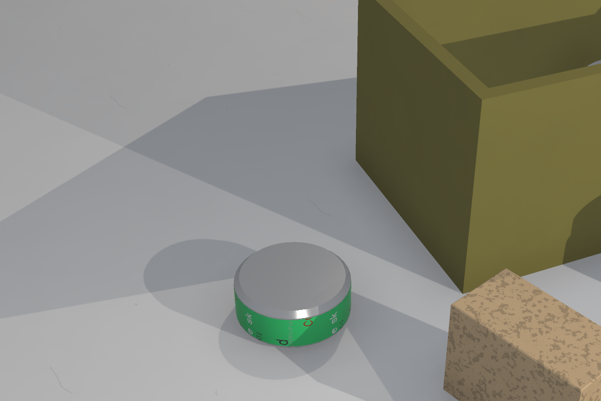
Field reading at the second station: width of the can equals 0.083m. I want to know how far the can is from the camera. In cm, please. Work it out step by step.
Actual span ~ 8.3 cm, as given
Edges: (234, 294), (351, 294)
Apparent span = 351 - 234 = 117 px
Focal length ~ 1020 px
Depth = focal length * actual span / apparent span = 1020 * 8.3 / 117 = 72.4 cm
